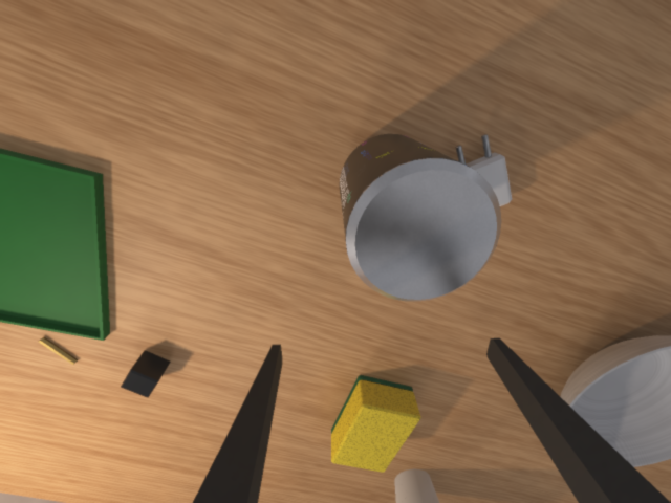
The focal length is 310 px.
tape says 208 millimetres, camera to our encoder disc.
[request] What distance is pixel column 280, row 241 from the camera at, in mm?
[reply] It's roughly 265 millimetres from the lens.
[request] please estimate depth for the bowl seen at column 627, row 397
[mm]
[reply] About 354 millimetres.
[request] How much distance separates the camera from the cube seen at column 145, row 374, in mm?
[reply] About 295 millimetres from the camera.
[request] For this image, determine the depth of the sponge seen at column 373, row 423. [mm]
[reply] About 313 millimetres from the camera.
